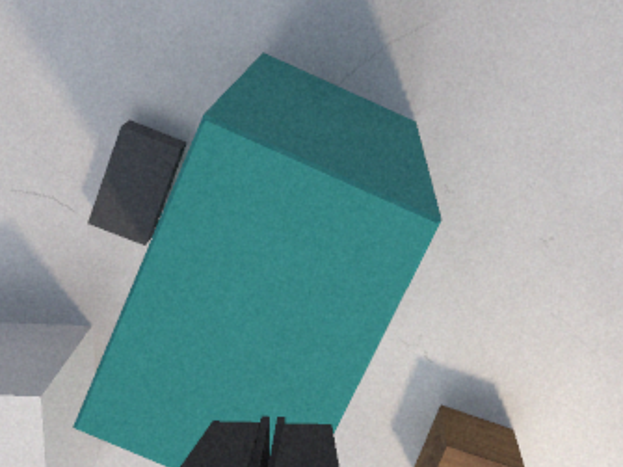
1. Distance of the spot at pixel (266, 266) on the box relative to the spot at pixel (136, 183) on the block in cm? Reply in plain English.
I get 10.2 centimetres.
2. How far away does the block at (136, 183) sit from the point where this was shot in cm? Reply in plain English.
About 26.7 centimetres from the camera.
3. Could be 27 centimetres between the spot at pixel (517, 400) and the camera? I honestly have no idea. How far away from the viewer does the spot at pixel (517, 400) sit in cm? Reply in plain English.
It's roughly 29.2 centimetres from the lens.
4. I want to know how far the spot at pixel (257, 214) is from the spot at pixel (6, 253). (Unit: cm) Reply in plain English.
Estimated: 14.2 centimetres.
